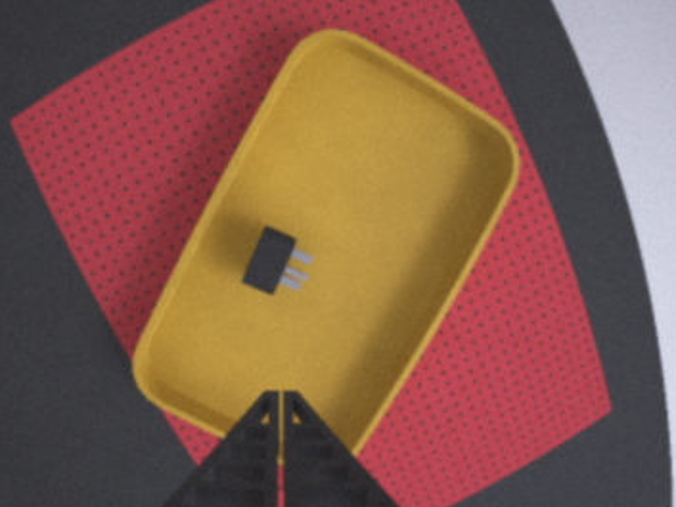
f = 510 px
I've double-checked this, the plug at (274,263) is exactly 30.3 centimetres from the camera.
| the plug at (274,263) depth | 30.3 centimetres. |
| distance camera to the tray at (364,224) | 33.4 centimetres. |
